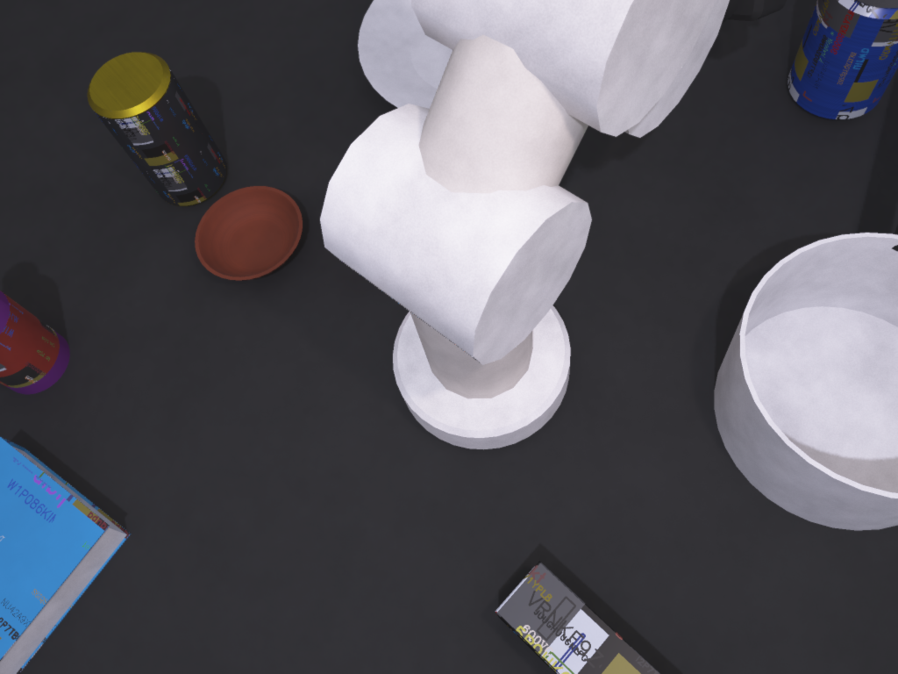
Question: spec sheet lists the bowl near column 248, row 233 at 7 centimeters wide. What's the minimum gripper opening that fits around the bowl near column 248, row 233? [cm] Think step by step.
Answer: Physical span = 7.0 cm, as given
There's nothing to calculate: the width is 7.0 cm.
